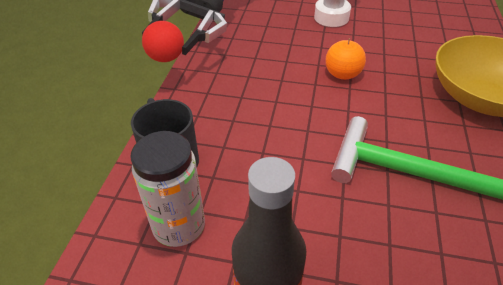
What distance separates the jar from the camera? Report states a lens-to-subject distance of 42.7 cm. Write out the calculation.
Depth = 42.7 cm (from the question)
Answer: 42.7 cm
